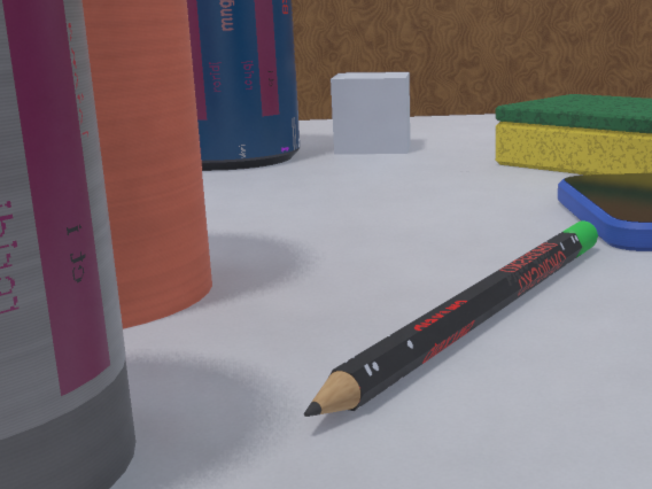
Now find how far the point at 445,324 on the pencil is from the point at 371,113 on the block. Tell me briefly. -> About 260mm, straight-line.
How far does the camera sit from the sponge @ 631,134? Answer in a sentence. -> The sponge @ 631,134 sits about 355mm away.
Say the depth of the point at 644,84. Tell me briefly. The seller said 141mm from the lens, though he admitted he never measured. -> Roughly 849mm from the viewpoint.
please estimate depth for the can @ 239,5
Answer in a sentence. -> I'd say 396mm.
